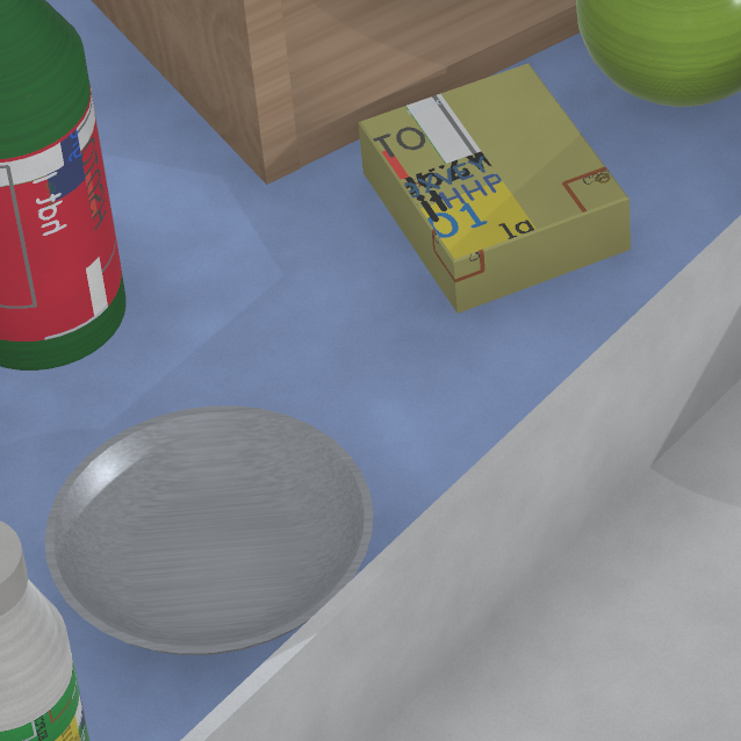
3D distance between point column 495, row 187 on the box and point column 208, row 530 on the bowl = 17.3 centimeters
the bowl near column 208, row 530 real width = 10.9 centimeters
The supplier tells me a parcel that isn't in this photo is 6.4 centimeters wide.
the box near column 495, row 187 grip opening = 7.7 centimeters
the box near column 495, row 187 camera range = 127.6 centimeters
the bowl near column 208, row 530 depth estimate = 119.1 centimeters
